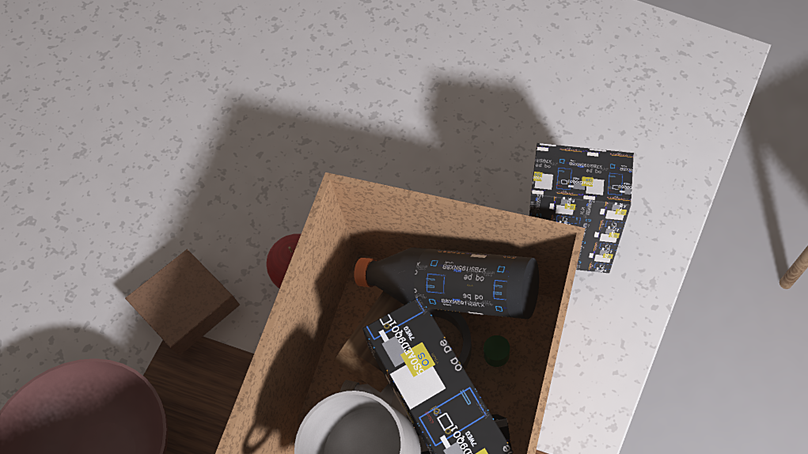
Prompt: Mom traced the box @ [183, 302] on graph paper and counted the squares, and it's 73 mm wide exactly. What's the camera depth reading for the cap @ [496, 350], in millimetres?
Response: It's 740 mm away.

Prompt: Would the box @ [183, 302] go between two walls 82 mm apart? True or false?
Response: true

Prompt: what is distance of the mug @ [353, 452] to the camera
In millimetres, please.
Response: The camera is 618 mm from the mug @ [353, 452].

